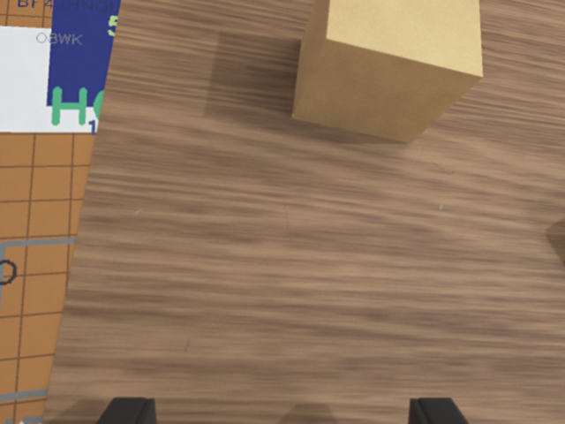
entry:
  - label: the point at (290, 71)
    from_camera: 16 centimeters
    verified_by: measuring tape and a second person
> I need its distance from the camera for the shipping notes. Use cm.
16 centimeters.
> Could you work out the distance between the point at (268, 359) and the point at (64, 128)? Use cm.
It comes to 9.9 centimeters.
